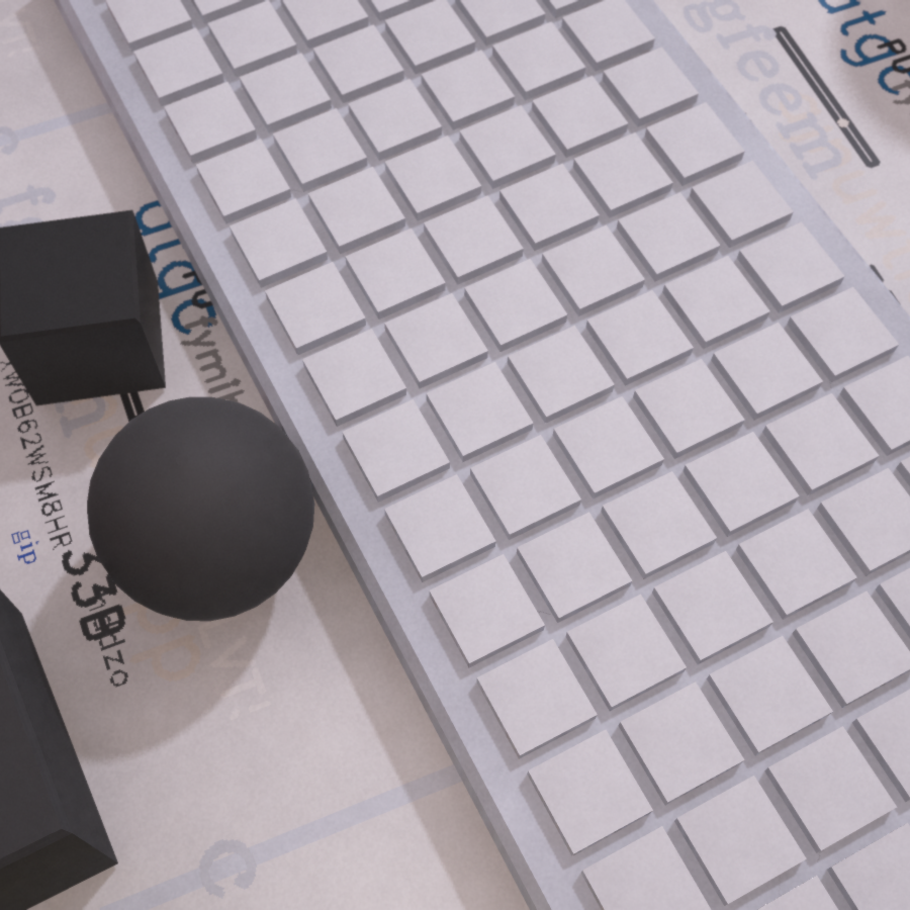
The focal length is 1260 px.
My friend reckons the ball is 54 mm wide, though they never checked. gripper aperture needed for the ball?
41 mm
